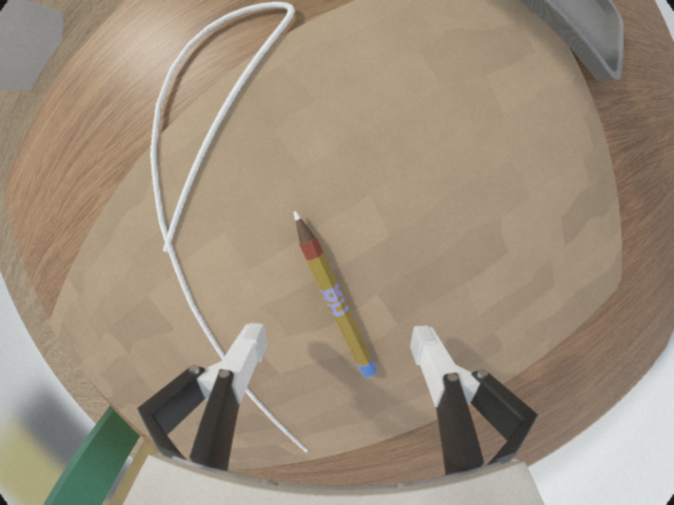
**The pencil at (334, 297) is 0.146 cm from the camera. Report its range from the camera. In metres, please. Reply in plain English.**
Roughly 0.146 metres. The 0.146 cm figure must have the wrong number or unit.

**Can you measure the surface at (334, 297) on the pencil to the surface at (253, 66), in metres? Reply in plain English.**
Close to 0.14 metres.

